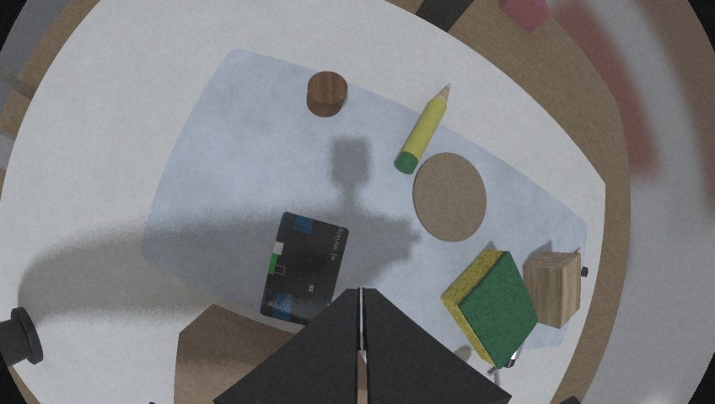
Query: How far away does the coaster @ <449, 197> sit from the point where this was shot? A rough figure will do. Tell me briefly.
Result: I'd say 21 centimeters.
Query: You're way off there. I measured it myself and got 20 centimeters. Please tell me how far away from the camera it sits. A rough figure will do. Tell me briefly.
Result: The depth is 20 centimeters.
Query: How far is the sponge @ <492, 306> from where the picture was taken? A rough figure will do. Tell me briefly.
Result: The camera is 17 centimeters from the sponge @ <492, 306>.
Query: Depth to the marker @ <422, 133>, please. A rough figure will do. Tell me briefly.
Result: 19 centimeters.
